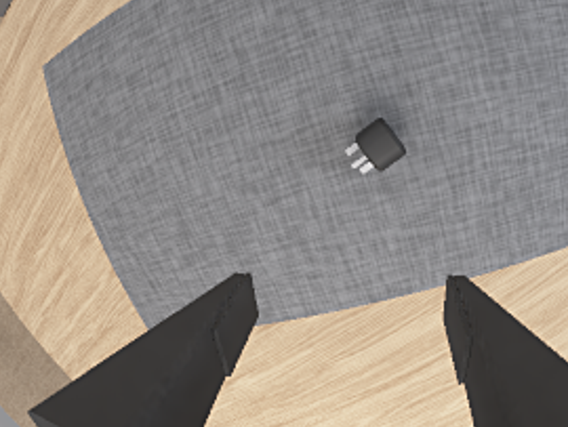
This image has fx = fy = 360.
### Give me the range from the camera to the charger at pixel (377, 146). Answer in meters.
0.288m

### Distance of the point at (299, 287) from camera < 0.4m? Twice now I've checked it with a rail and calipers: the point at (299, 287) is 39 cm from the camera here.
yes

